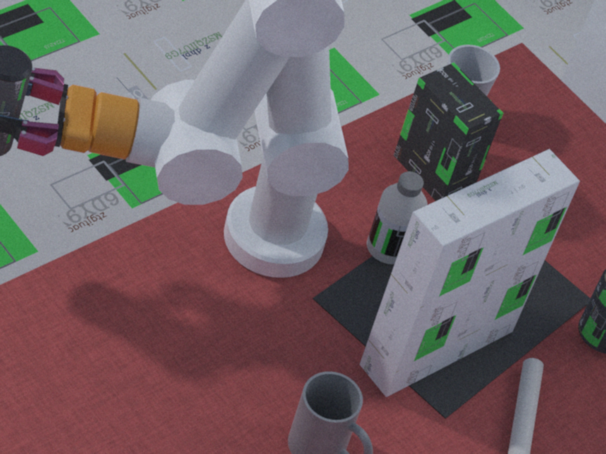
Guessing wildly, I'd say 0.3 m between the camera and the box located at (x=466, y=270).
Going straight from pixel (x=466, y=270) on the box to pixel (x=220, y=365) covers 0.32 m.
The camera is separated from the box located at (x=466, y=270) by 2.05 m.
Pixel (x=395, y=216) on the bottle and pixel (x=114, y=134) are 0.39 m apart.
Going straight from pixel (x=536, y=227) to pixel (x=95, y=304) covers 0.53 m.
